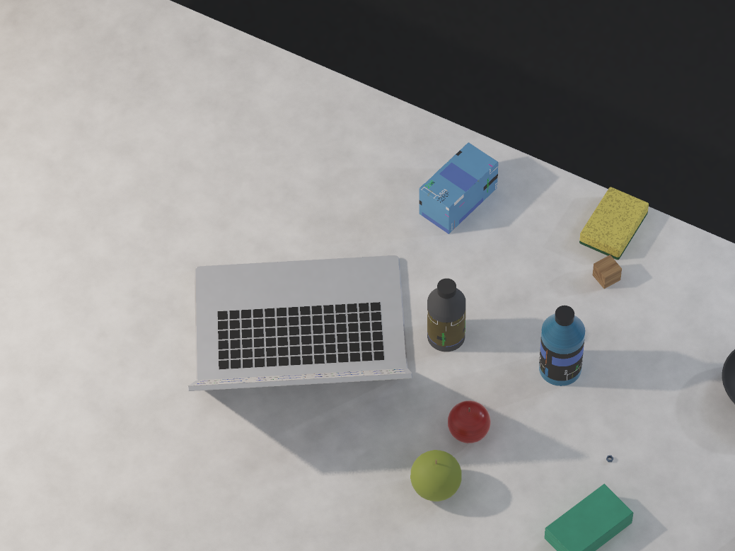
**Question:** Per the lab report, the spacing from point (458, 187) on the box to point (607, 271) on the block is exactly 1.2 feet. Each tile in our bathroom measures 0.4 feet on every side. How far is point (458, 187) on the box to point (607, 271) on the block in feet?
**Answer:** 1.2

